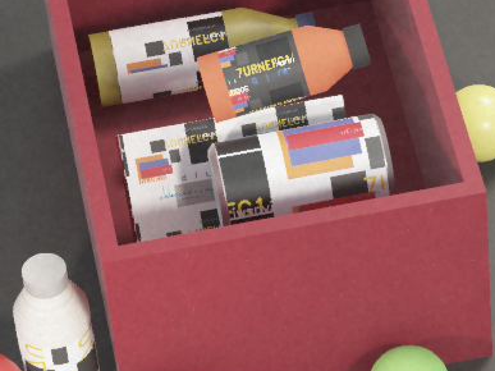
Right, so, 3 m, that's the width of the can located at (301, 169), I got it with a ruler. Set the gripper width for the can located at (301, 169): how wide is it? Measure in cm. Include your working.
3 m can't be right, so I'll go by the picture.
Depth ≈ 242.6 cm
Edge pixels: (293, 128), (308, 209)
Size in the image = √((308 - 293)² + (209 - 128)²) = 82 px
Focal length ≈ 3510 px
Actual size = depth × size in the image / focal length = 242.6 × 82 / 3510 = 5.7 cm
